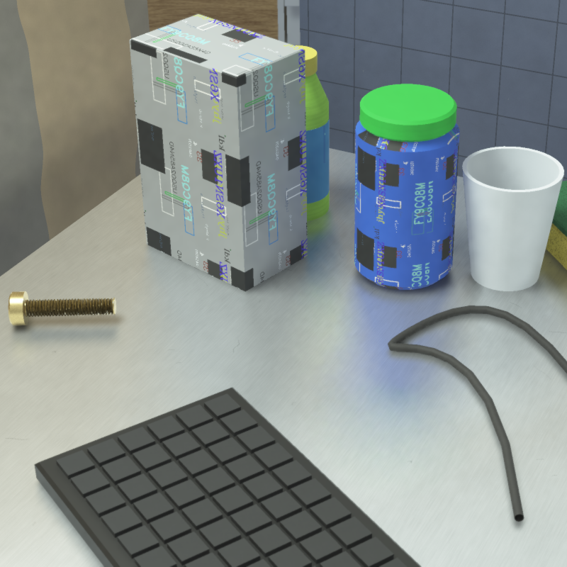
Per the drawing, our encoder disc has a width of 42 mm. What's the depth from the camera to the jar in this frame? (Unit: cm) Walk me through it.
True span: about 6.8 cm
Edge pixels: (355, 184), (456, 189)
Span in the image = sqrt((456 - 355)^2 + (189 - 184)^2) = 101 px
Focal length: about 1330 px
Depth = focal length * true span / span in the image = 1330 * 6.8 / 101 = 89.5 cm
